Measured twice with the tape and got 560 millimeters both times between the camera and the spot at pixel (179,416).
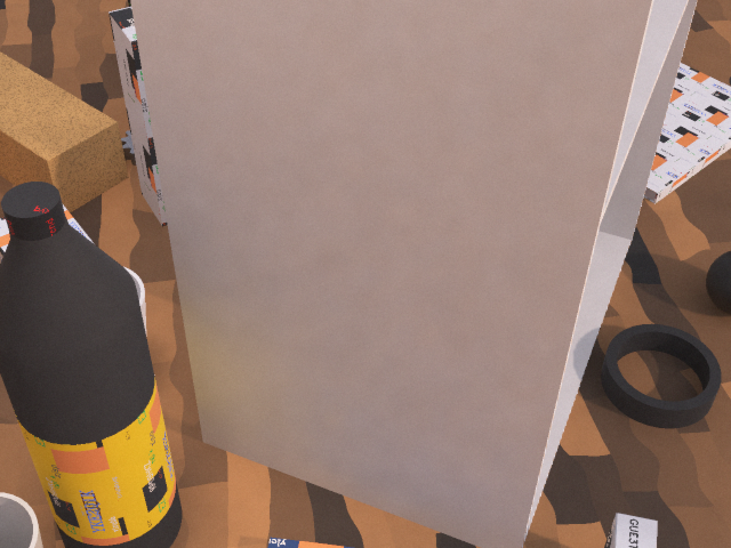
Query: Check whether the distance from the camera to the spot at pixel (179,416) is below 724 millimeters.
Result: Yes.
